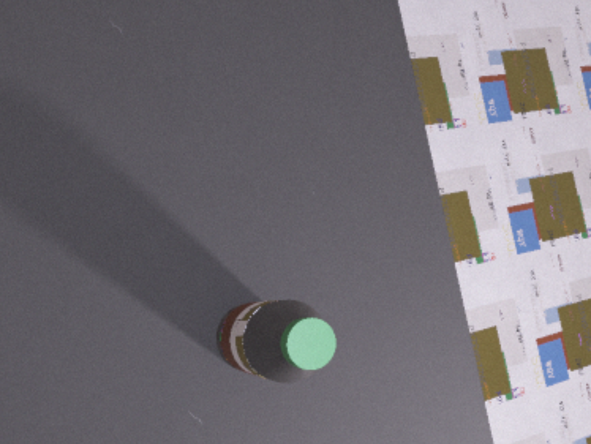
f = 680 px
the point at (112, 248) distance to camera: 516 mm
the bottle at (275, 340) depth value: 414 mm
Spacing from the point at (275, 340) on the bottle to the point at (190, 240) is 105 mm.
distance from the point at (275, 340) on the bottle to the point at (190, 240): 105 mm
